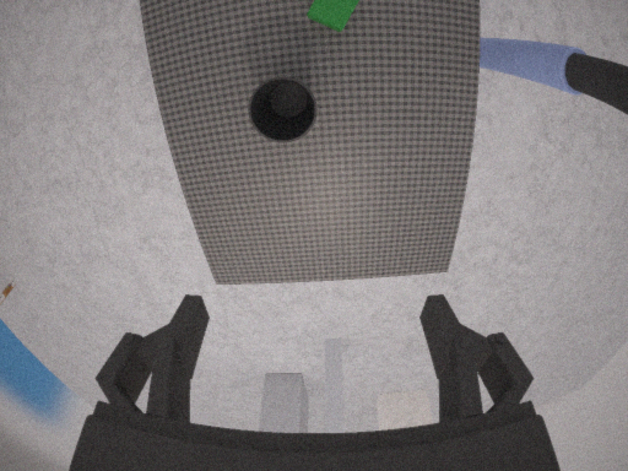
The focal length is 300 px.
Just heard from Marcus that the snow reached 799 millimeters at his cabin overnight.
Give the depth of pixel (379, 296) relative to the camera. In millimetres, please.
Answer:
Roughly 1684 millimeters from the viewpoint.
